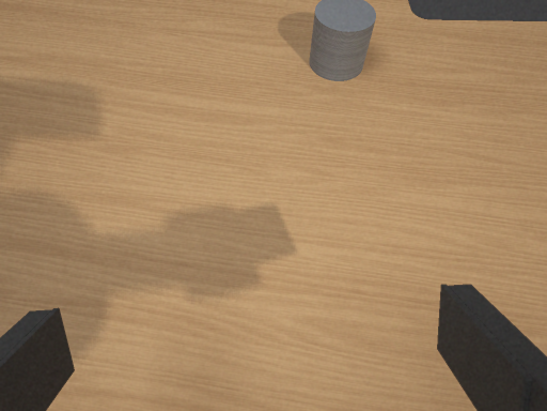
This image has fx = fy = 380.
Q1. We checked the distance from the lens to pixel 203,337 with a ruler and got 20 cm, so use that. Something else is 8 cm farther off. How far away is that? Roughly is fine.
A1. Going by the figure you gave, it's 28 cm.

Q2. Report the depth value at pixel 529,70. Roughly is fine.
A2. That's 31 cm.

